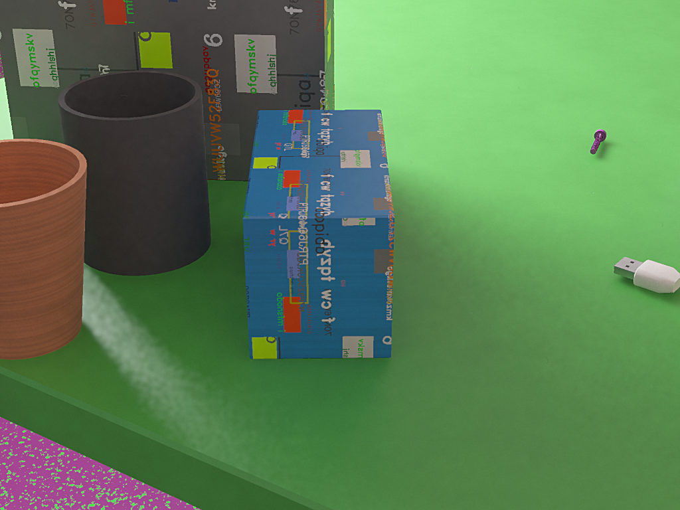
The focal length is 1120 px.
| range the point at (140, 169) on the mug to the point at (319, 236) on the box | 11.6 cm. |
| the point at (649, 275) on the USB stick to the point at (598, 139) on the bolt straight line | 18 cm. |
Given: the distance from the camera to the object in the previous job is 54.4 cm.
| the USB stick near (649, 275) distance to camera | 55 cm. |
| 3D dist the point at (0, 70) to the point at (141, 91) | 222 cm. |
